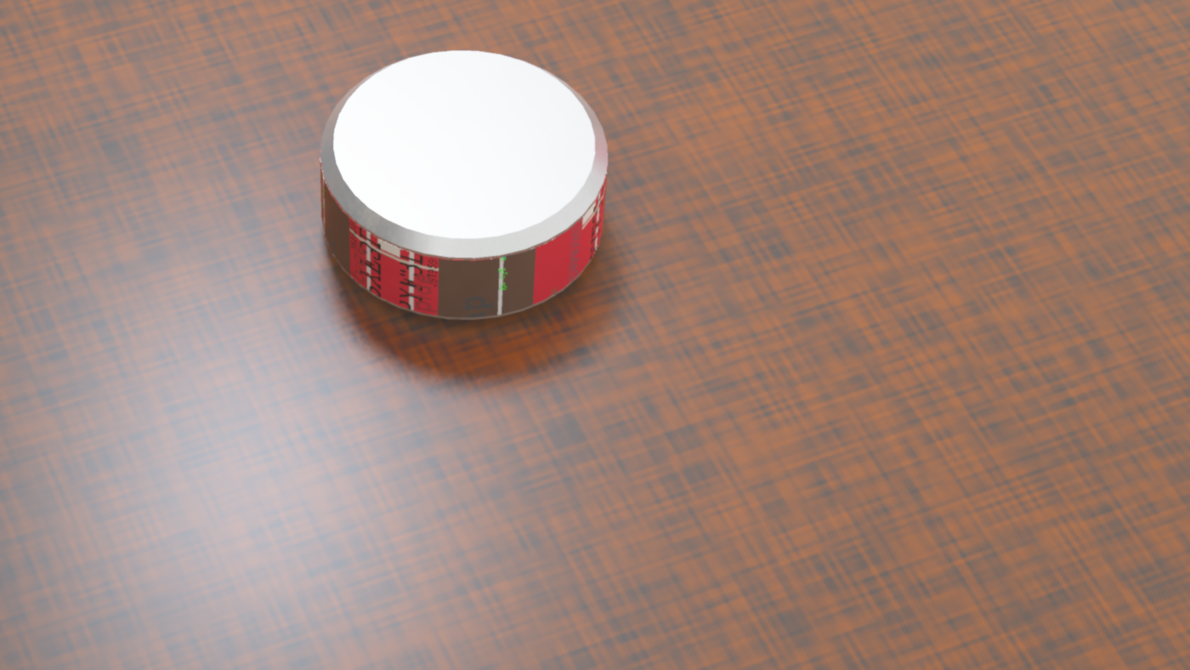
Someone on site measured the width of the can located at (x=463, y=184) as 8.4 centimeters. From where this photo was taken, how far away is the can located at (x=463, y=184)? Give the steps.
True span ~ 8.4 cm (your figure)
Edges: (320, 185), (606, 185)
Span in pixels = 606 - 320 = 286 px
Focal length ~ 3250 px
Depth = focal length * true span / span in pixels = 3250 * 8.4 / 286 = 95.5 cm
